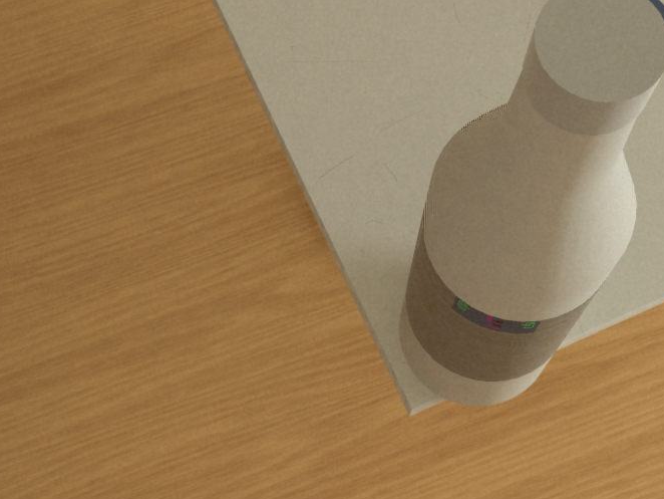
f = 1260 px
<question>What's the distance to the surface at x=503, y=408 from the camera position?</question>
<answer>~61.9 cm</answer>
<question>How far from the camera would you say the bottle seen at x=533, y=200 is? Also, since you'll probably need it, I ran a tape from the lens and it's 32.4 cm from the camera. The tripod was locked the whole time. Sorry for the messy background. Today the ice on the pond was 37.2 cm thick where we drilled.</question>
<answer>32.4 cm</answer>
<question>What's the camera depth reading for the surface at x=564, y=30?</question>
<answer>~27.7 cm</answer>
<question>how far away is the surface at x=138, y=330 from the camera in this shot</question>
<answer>~63 cm</answer>
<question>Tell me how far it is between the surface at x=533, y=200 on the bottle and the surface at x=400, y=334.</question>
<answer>~17.1 cm</answer>
